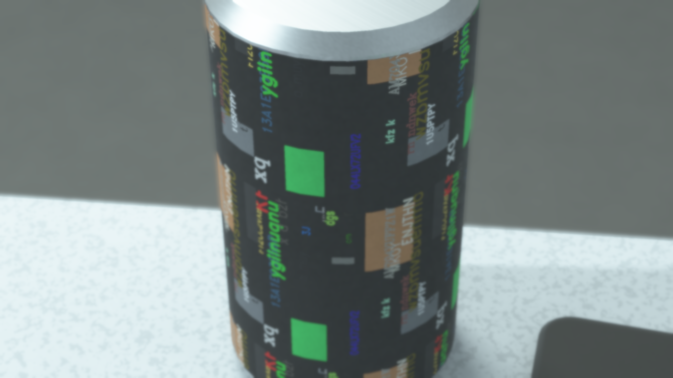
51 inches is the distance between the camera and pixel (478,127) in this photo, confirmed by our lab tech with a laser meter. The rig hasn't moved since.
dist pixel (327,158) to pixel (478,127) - 41.8 inches
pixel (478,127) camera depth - 51 inches
